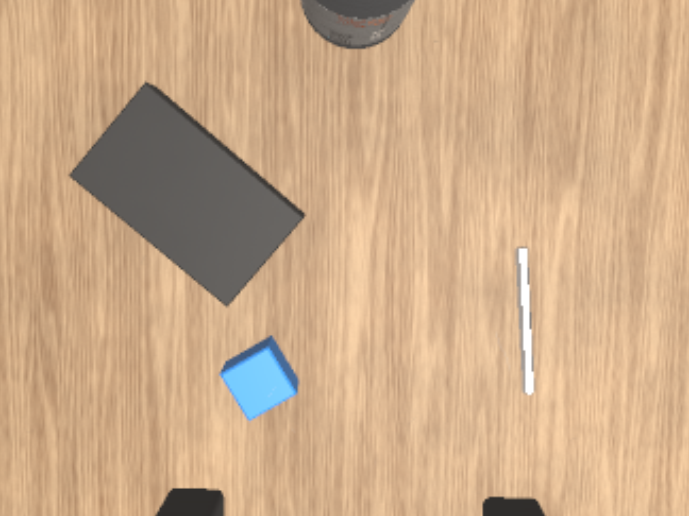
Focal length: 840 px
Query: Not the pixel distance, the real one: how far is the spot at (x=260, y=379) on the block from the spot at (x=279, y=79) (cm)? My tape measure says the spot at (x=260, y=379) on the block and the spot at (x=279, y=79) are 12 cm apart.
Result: Measured point to point, the spot at (x=260, y=379) on the block and the spot at (x=279, y=79) are 12 cm apart.
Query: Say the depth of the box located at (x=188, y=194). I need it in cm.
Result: The depth of the box located at (x=188, y=194) is 32.3 cm.
